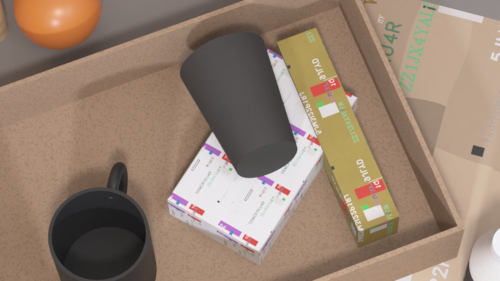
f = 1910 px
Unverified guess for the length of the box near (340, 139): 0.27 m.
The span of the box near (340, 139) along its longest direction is 0.19 m.
